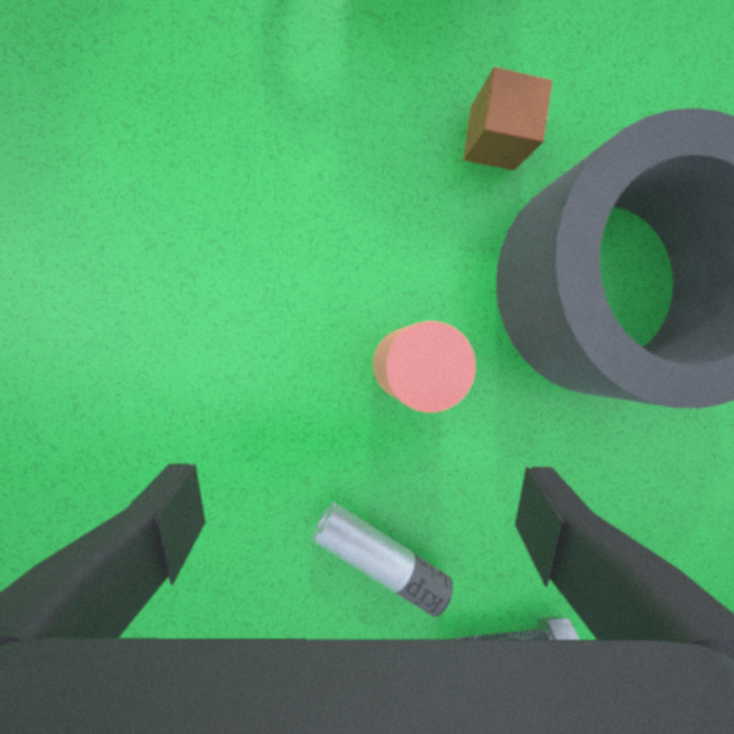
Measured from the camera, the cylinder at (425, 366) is 14 cm away.
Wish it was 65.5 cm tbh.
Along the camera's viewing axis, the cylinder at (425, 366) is 14 cm out.
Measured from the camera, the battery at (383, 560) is 16.3 cm away.
